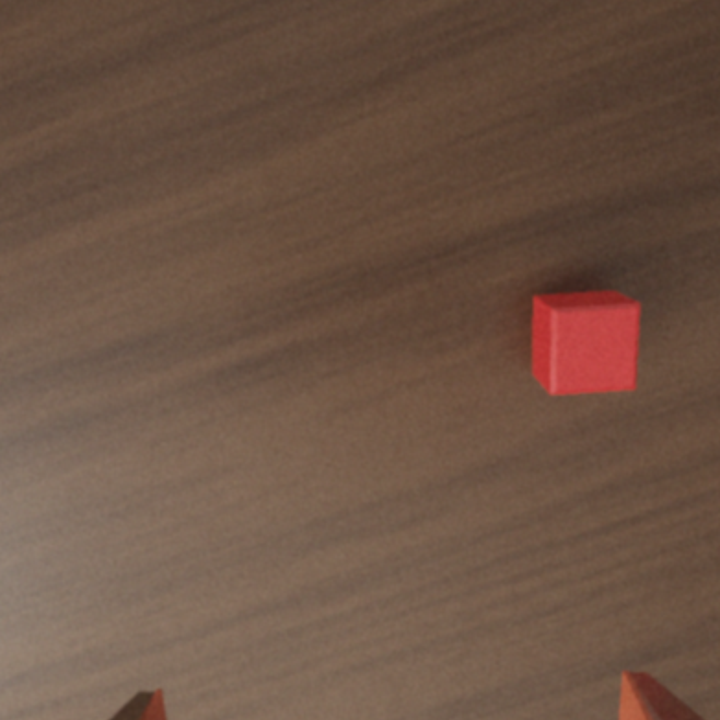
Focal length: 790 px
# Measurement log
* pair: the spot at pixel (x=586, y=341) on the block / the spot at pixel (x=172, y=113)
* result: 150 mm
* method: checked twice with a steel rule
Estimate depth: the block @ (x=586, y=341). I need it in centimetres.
24.9 cm.
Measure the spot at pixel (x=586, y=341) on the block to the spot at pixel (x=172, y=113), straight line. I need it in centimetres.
15 cm.
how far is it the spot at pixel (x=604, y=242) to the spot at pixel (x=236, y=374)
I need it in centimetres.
13.5 cm.
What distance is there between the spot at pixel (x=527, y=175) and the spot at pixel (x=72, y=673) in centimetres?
25.4 cm.
